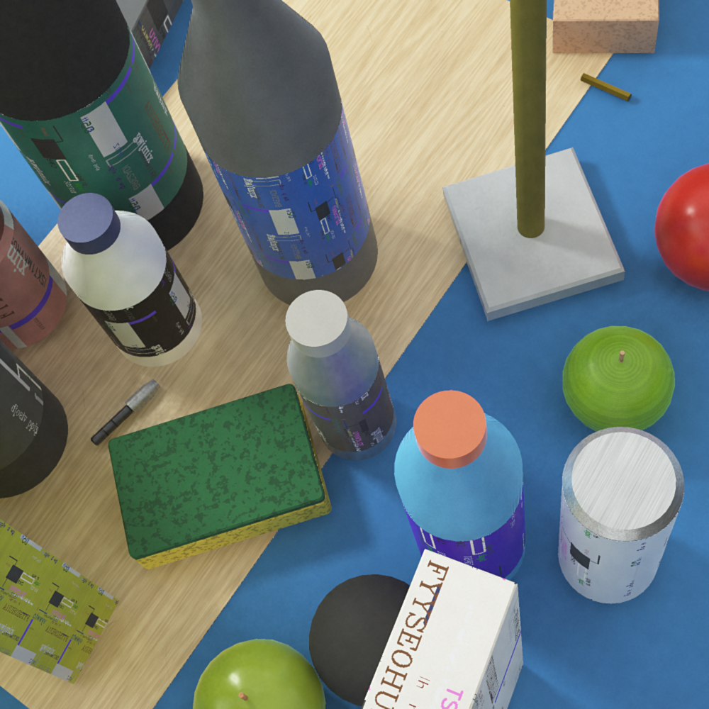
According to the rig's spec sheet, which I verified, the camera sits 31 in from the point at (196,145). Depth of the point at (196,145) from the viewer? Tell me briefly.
Using the given value, 31 in.

